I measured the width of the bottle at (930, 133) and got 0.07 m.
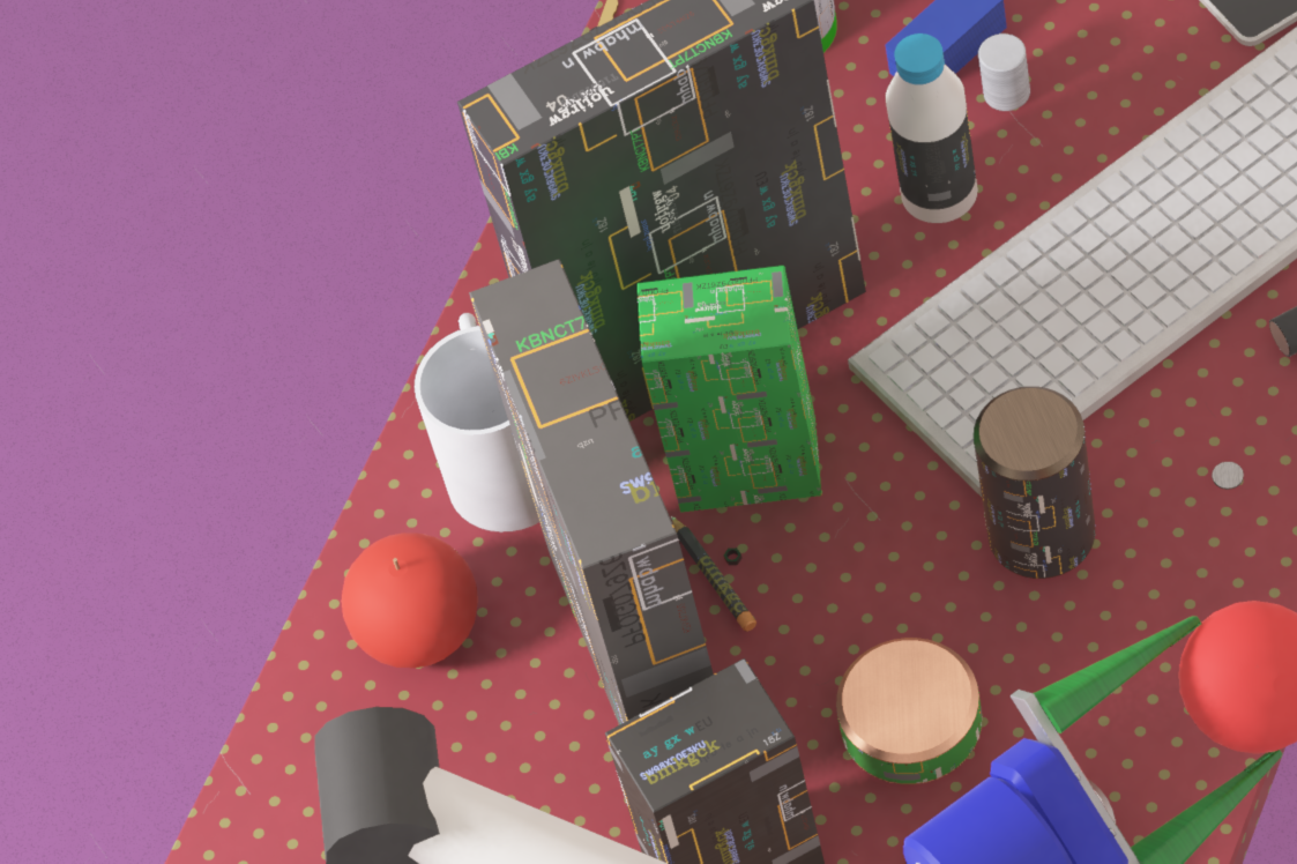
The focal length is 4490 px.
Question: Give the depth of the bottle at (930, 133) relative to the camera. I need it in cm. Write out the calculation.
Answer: Physical span ≈ 7.0 cm (your figure)
Opposite edges: (892, 134), (968, 122)
Span in the image = √((968 - 892)² + (134 - 122)²) = 77 px
Depth = focal length · physical span / span in the image = 4490 · 7.0 / 77 = 408.2 cm
